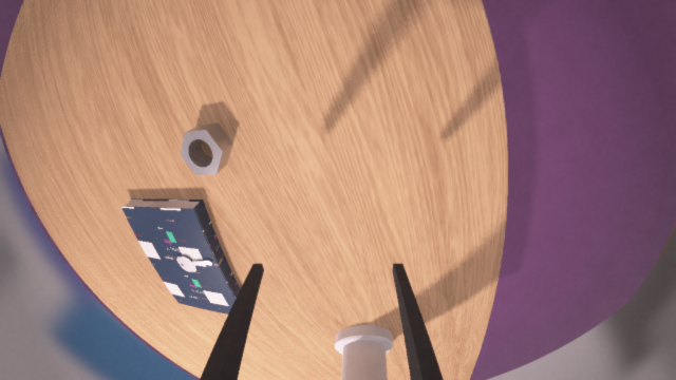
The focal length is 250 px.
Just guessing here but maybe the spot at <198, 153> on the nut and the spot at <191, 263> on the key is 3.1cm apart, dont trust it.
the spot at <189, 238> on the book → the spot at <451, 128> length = 27.3cm
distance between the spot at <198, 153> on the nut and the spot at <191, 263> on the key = 13.9cm
